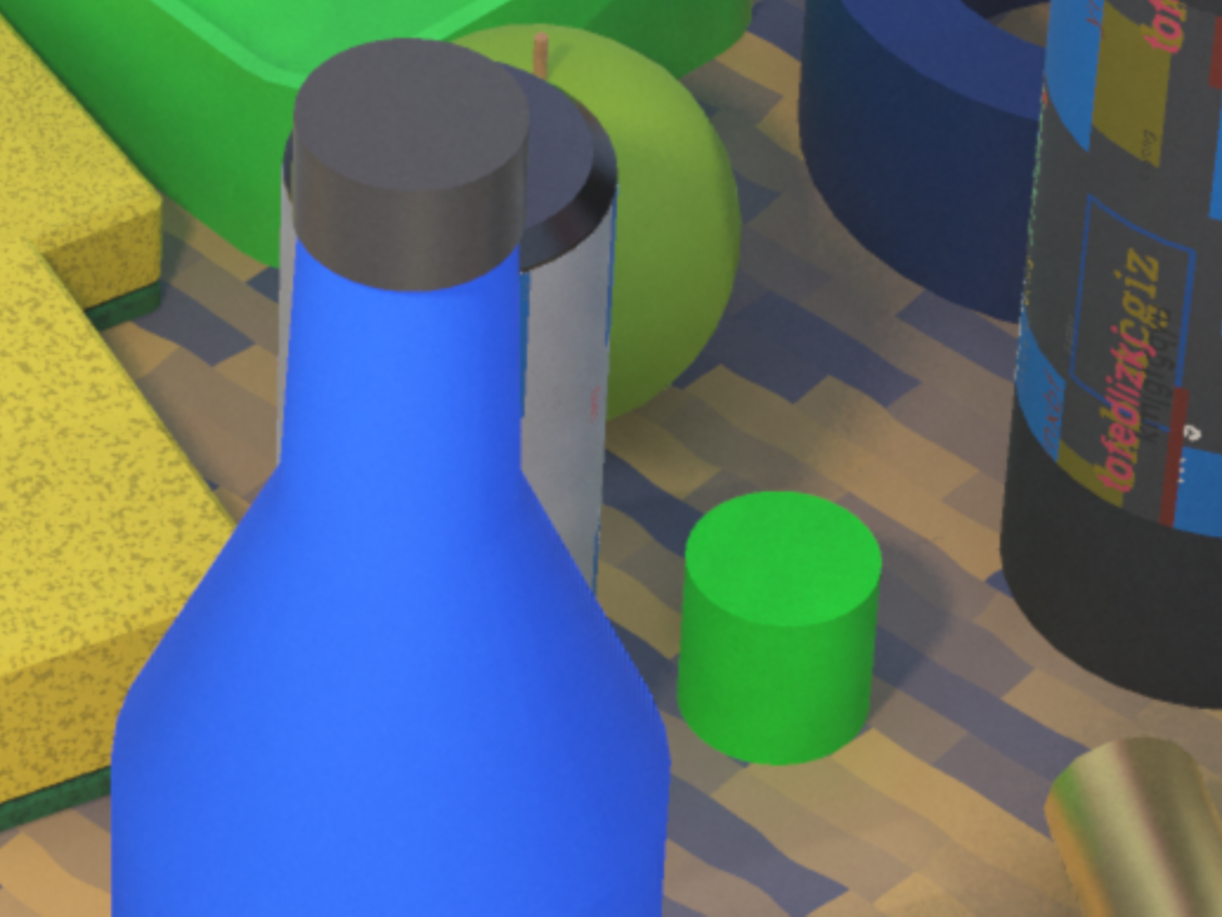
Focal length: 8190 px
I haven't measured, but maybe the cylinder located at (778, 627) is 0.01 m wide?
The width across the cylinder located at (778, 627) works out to 0.03 m.
